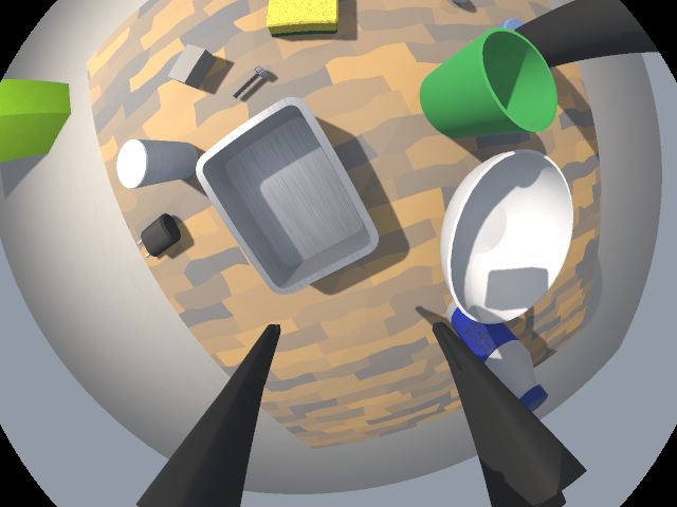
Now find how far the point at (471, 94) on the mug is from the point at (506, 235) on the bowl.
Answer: 190 mm
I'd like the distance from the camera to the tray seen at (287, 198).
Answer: 217 mm
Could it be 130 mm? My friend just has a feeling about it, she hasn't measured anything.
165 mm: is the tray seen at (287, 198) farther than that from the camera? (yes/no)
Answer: yes
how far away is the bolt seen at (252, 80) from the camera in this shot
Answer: 168 mm
